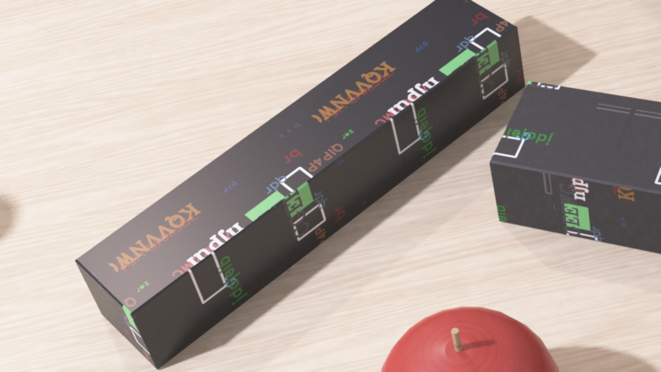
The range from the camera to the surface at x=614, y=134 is 57 centimeters.
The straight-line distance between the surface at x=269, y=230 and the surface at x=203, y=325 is 5 centimeters.
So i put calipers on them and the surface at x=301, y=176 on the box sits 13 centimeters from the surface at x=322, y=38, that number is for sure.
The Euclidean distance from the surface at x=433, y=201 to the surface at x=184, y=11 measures 19 centimeters.
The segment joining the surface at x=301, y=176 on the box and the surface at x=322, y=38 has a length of 13 centimeters.
